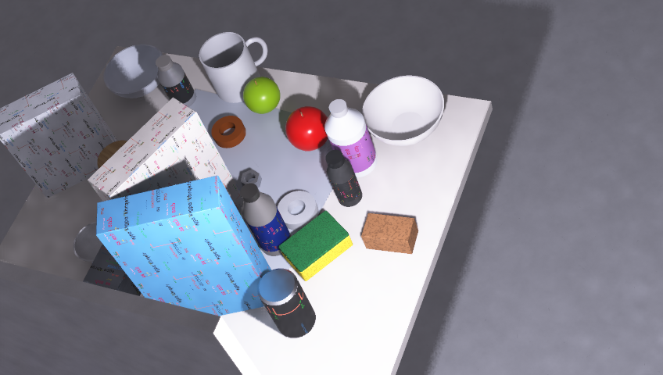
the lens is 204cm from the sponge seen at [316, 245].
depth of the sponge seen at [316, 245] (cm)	204
